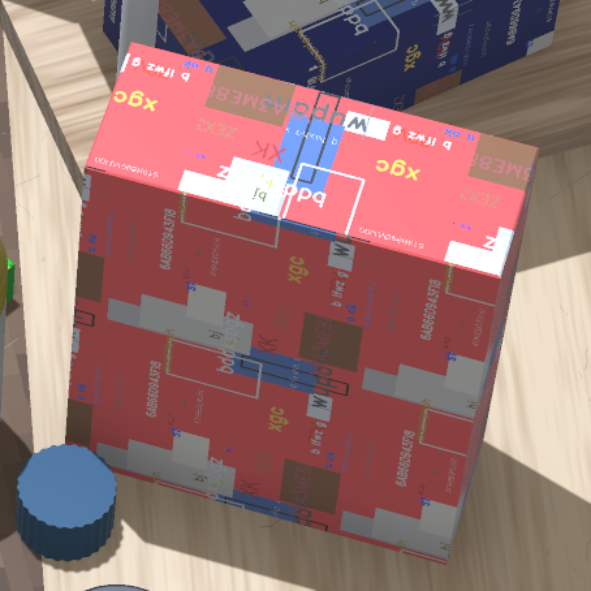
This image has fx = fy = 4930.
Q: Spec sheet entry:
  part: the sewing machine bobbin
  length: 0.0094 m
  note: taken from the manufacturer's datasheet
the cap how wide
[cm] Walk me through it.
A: Depth ~ 197.8 cm
Endpoints: (17, 500), (115, 505)
Size in pixels = sqrt((115 - 17)**2 + (505 - 500)**2) = 98 px
Real size = depth * size in pixels / focal length = 197.8 * 98 / 4930 = 3.9 cm
